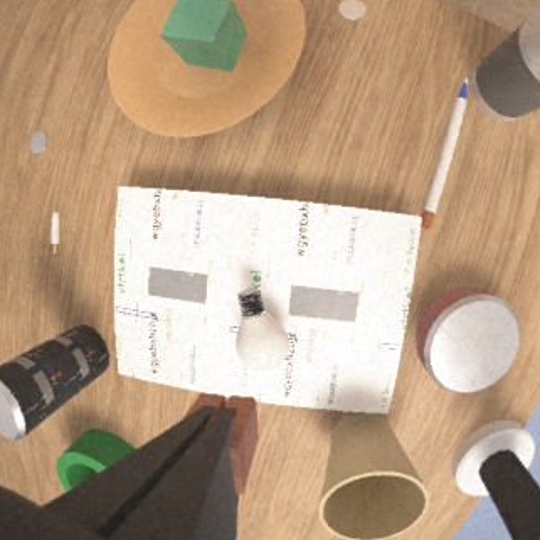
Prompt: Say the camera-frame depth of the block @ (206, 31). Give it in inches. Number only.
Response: 8

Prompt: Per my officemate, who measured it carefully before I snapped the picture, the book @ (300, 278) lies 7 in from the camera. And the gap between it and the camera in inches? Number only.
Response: 7

